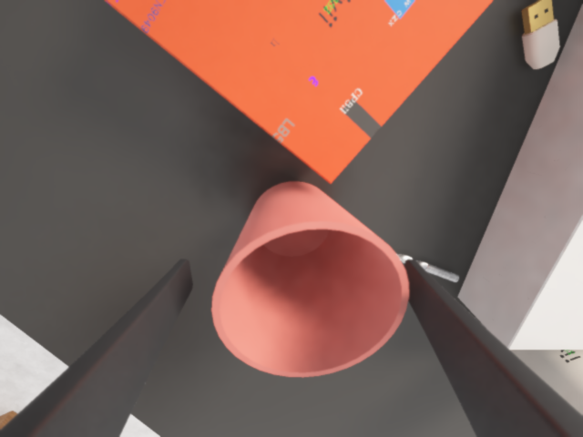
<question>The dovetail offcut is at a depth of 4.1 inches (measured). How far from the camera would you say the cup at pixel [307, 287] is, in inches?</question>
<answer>About 6.9 inches</answer>
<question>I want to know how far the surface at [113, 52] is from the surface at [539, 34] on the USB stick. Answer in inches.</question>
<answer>About 8.7 inches</answer>
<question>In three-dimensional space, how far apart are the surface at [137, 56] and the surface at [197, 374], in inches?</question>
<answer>About 9.4 inches</answer>
